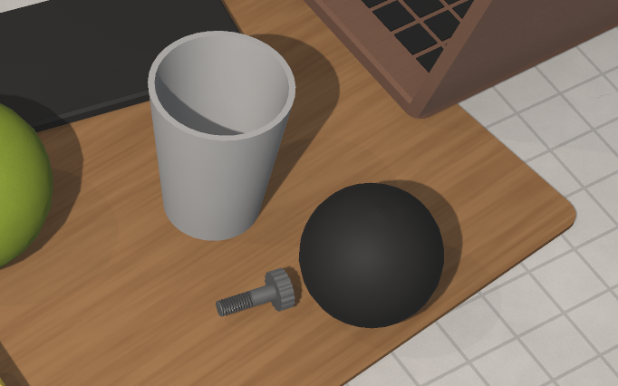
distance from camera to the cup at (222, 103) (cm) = 104.7
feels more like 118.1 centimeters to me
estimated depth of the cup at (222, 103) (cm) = 104.7
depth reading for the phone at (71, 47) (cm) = 110.9
